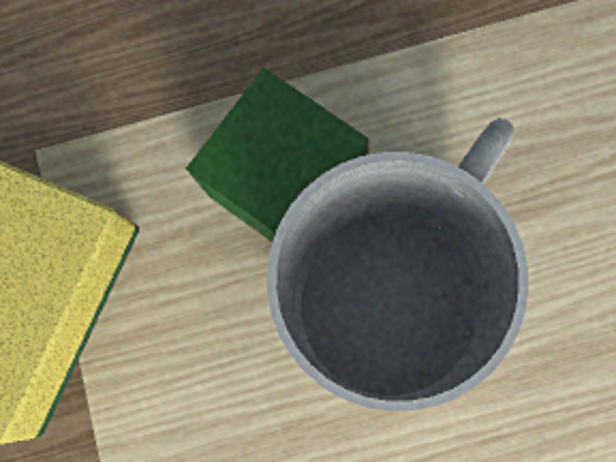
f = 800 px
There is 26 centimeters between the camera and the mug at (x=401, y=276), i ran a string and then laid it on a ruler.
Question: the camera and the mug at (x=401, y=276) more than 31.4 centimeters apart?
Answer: No.

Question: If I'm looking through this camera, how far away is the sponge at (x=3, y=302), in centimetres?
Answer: 24.3

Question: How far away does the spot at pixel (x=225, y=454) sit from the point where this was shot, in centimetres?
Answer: 25.7

